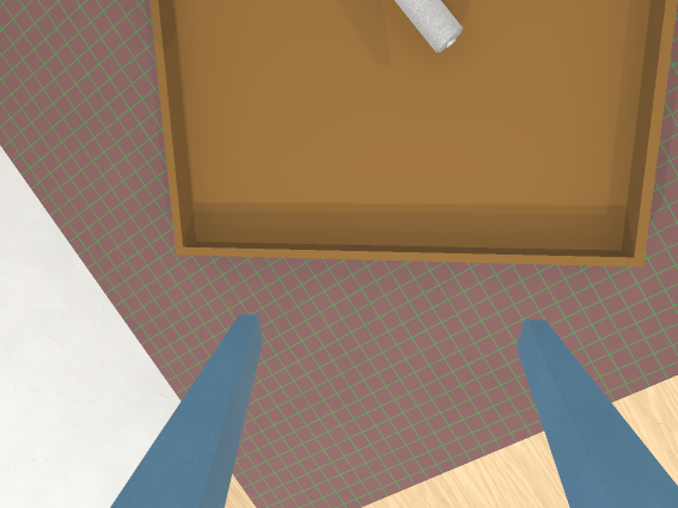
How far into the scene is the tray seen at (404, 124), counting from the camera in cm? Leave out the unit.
21
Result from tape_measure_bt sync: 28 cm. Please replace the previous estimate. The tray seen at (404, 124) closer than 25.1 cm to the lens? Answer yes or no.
no
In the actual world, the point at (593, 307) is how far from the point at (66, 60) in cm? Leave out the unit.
39.6
